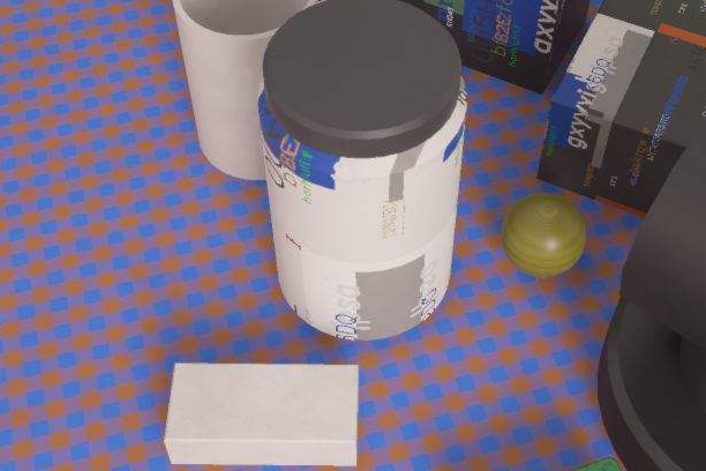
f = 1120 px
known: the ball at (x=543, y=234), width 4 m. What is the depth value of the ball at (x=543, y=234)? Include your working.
4 m can't be right, so I'll go by the picture.
Actual size: about 3.8 cm
Endpoints: (501, 234), (585, 234)
Apparent size = 585 - 501 = 84 px
Depth = focal length * actual size / apparent size = 1120 * 3.8 / 84 = 50.7 cm
